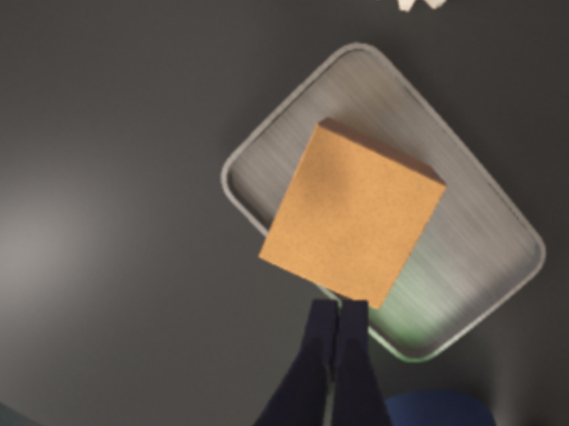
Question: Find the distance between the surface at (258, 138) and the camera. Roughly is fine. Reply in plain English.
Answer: Roughly 0.21 metres from the viewpoint.

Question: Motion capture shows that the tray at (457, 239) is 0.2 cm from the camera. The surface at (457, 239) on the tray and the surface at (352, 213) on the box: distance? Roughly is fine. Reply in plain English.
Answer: It's about 0.08 metres.

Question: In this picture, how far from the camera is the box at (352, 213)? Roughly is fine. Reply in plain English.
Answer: 0.16 metres from the camera.

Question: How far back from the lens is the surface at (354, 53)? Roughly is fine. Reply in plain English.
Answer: About 0.18 metres from the camera.

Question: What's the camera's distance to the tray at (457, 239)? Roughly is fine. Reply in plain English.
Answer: 0.2 cm can't be right. It looks like about 0.2 metres.

